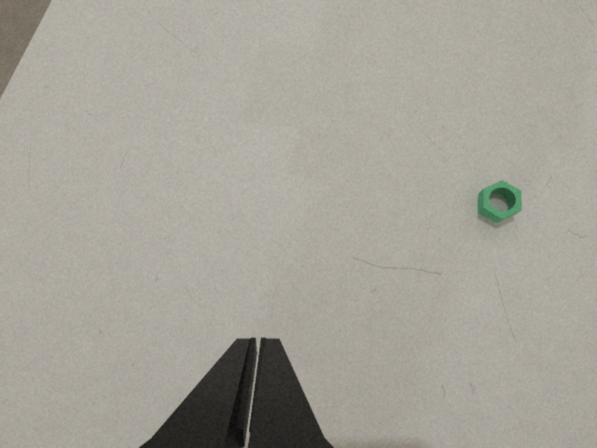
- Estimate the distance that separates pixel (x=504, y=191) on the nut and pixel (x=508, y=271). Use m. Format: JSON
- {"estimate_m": 0.029}
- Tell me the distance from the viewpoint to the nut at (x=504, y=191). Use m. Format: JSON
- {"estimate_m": 0.139}
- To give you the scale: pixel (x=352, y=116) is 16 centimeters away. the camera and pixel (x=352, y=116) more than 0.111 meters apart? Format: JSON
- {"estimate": true}
